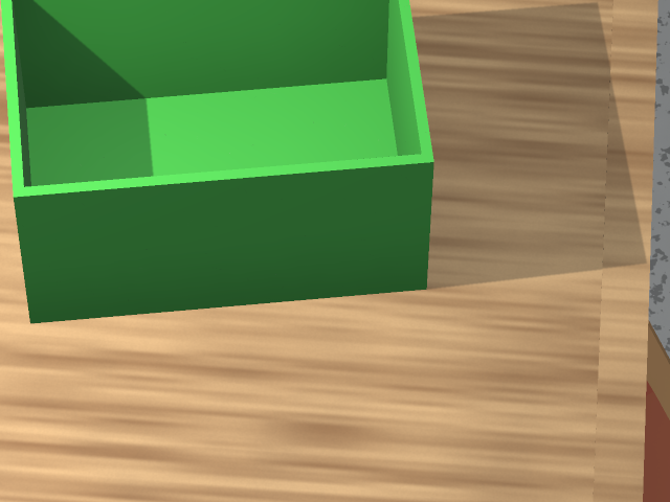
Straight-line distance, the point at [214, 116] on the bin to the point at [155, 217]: 3.7 inches.
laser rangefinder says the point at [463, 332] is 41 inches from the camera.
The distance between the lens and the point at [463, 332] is 41 inches.
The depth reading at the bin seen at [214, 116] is 42.7 inches.
